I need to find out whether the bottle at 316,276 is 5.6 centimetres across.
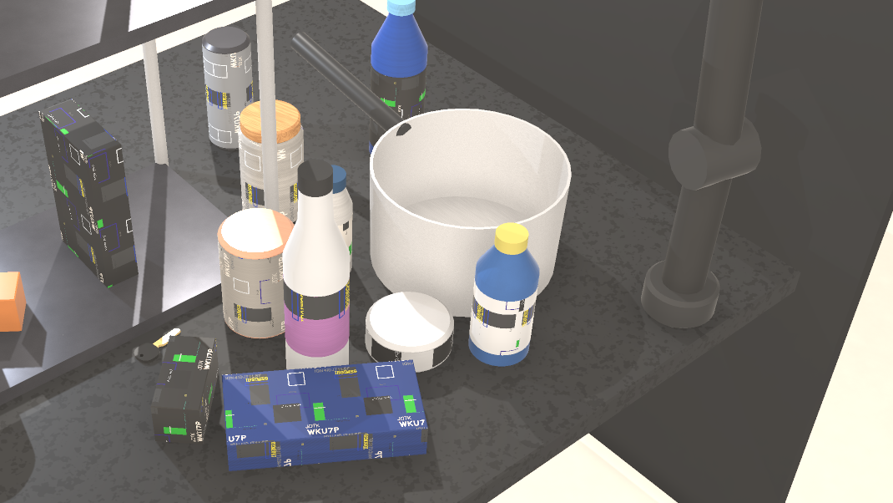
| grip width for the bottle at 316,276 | 5.8 centimetres |
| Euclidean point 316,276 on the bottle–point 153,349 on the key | 21.4 centimetres |
